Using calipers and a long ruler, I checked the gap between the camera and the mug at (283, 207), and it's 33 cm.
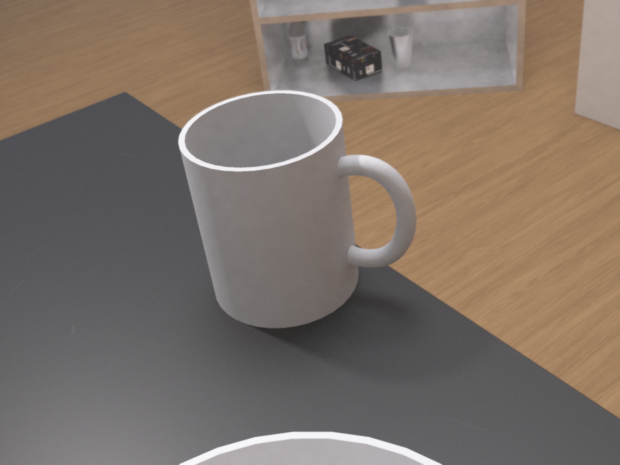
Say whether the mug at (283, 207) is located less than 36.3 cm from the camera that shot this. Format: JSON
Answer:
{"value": true}
